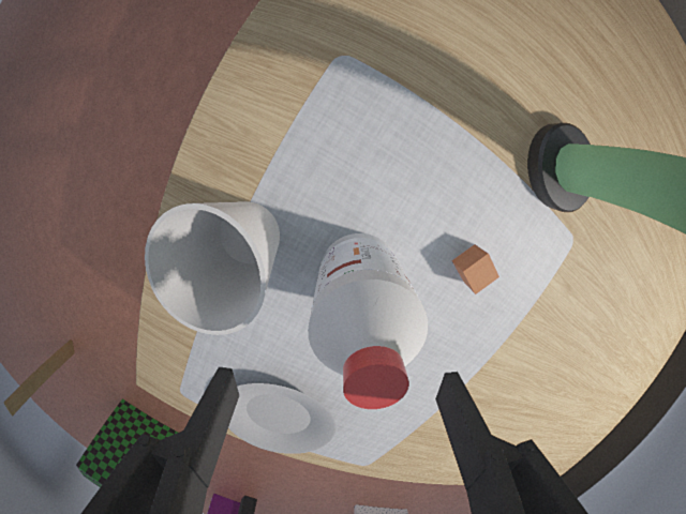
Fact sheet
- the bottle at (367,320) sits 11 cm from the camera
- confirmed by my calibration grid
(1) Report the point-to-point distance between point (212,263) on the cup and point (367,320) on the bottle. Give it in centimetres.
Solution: 12.5 cm
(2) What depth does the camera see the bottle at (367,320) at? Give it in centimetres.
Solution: 11 cm
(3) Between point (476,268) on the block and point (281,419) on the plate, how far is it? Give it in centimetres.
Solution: 24.7 cm
